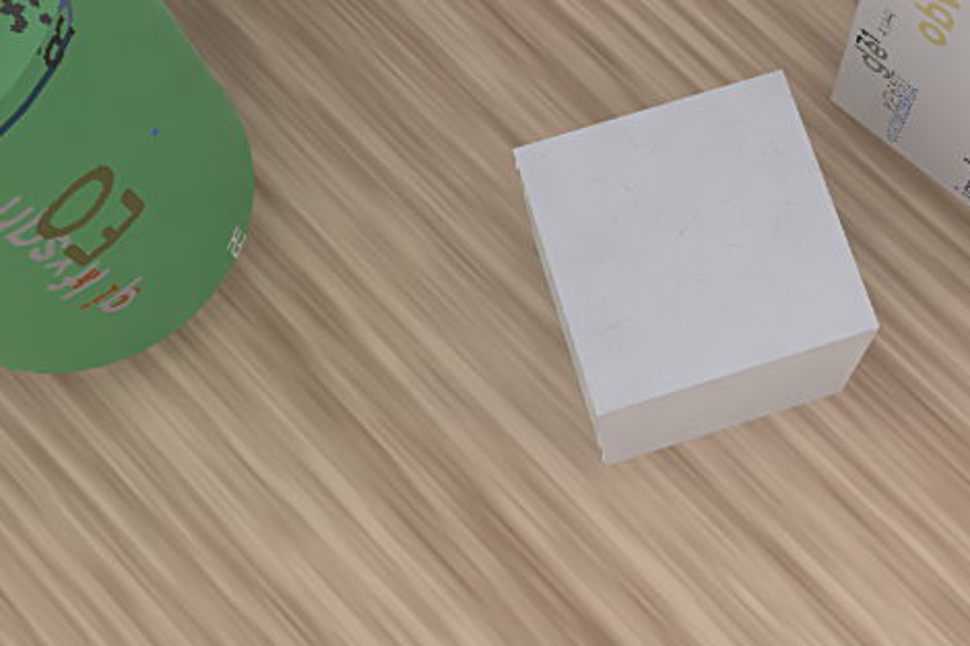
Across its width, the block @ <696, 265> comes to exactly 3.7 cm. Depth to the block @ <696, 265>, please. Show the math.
Physical size = 3.7 cm (from the question)
Edge pixels: (556, 308), (839, 219)
Size in the image = √((839 - 556)² + (308 - 219)²) = 297 px
Focal length ≈ 1410 px
Depth = focal length × physical size / size in the image = 1410 × 3.7 / 297 = 17.6 cm
